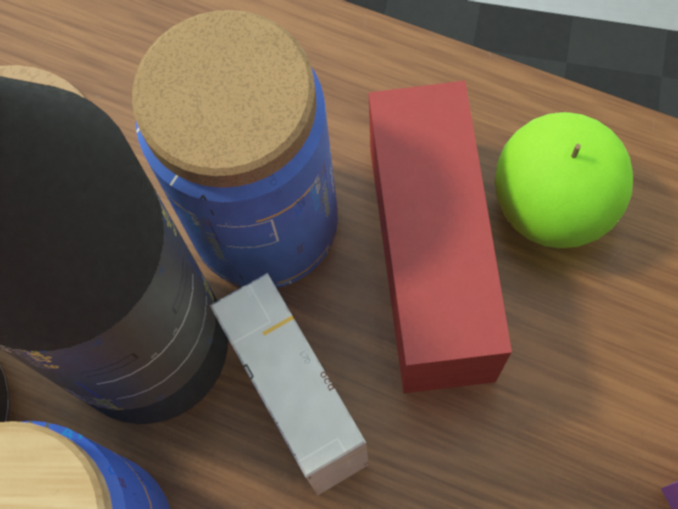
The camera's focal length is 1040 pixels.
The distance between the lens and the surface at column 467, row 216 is 0.433 m.
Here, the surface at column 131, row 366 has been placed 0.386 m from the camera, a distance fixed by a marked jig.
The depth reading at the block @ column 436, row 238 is 0.441 m.
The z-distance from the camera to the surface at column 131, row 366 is 0.386 m.
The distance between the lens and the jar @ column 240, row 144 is 0.371 m.
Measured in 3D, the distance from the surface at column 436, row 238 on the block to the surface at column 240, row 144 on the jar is 0.109 m.
